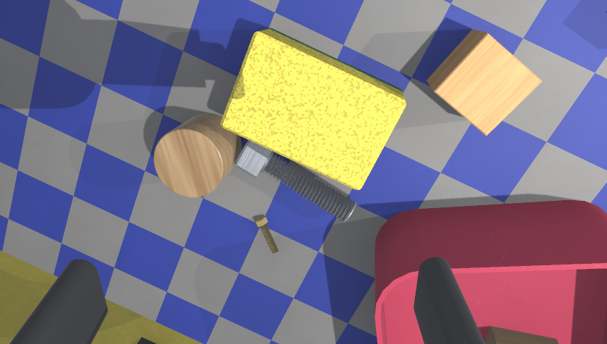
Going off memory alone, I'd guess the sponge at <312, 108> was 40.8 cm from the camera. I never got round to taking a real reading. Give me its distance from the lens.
That's 24.7 cm.

